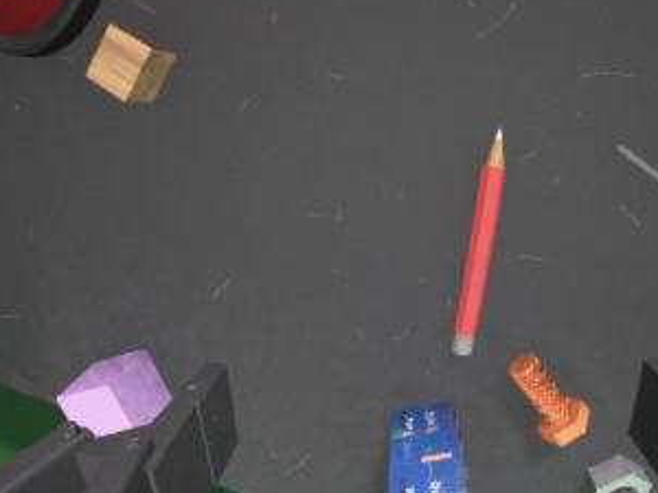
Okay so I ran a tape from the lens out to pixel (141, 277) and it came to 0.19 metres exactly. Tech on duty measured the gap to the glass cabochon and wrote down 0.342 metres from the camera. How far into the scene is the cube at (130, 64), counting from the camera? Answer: 0.148 metres
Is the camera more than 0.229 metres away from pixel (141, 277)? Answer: nope
